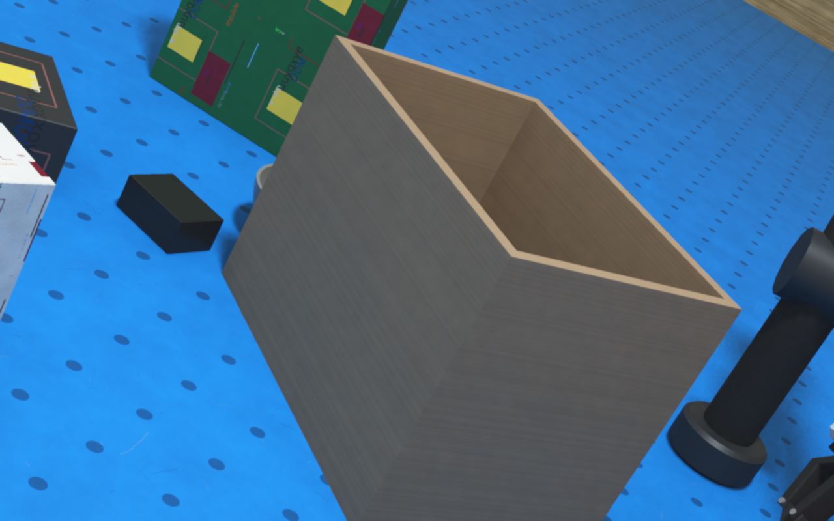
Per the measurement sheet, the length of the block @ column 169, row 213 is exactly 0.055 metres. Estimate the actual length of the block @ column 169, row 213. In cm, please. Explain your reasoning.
Real size = 5.5 cm (your figure)
So the length is 5.5 cm.
